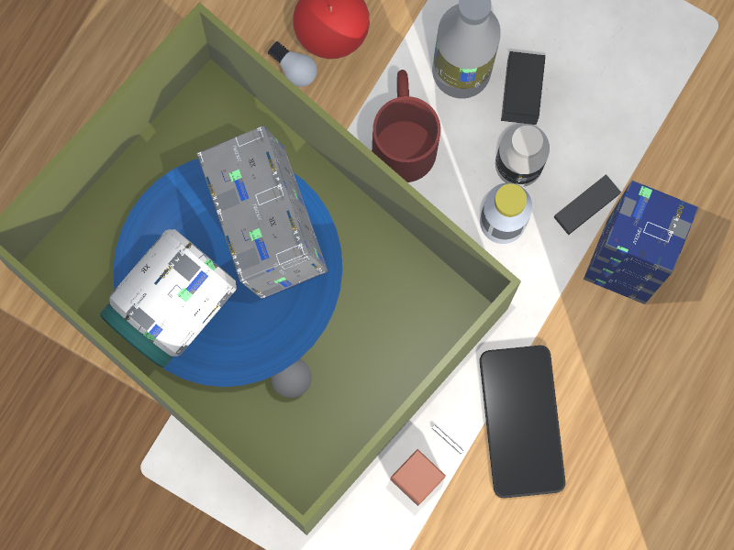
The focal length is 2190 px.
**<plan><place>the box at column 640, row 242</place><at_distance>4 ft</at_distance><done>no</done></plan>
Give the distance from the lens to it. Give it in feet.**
around 7 ft

